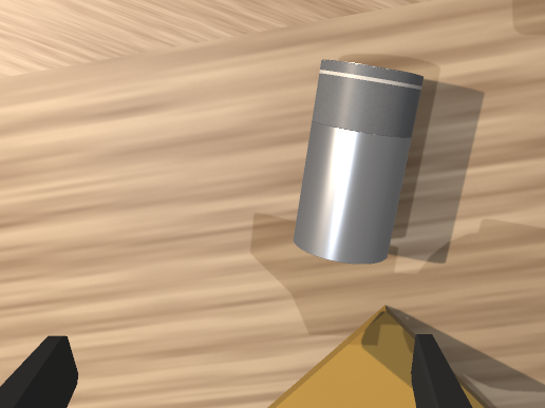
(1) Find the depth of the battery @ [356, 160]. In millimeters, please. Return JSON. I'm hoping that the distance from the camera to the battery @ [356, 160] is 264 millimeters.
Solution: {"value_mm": 158}
